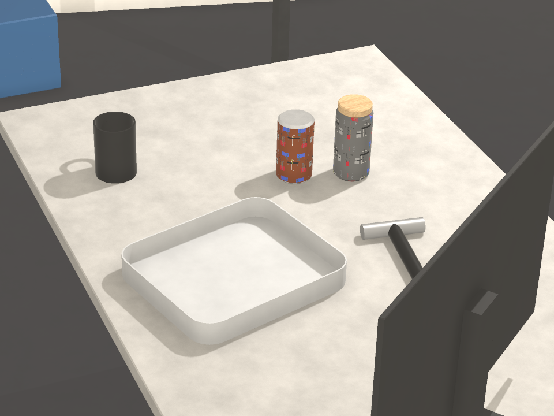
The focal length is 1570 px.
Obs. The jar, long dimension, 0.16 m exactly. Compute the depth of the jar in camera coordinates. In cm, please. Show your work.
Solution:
Real size = 16.0 cm (your figure)
Edge pixels: (351, 181), (355, 94)
Size in pixels = √((355 − 351)² + (181 − 94)²) = 87 px
Depth = focal length × real size / size in pixels = 1570 × 16.0 / 87 = 288.7 cm
